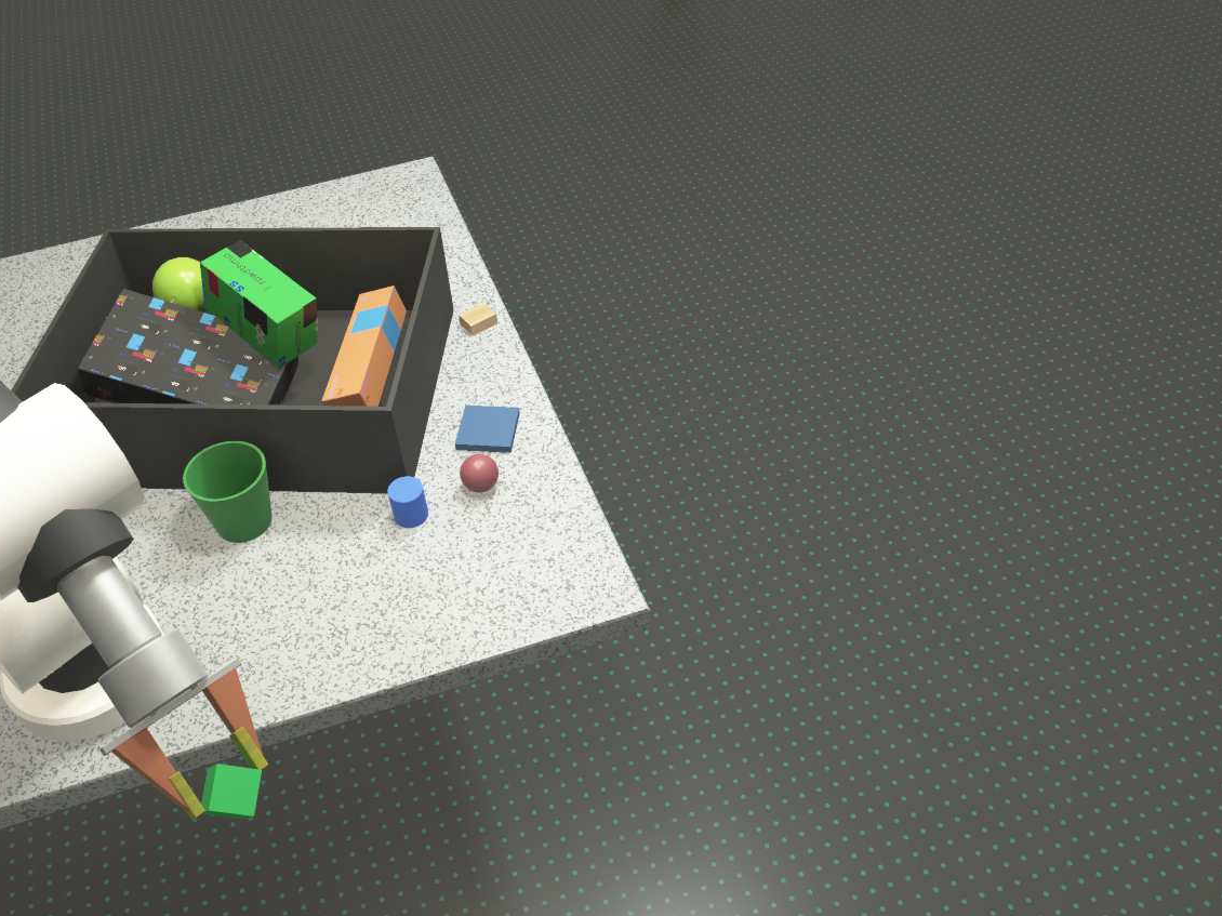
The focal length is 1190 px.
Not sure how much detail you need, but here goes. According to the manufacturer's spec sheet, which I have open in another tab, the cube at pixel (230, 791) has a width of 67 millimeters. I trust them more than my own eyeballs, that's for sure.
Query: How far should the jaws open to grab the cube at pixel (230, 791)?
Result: 67 millimeters.
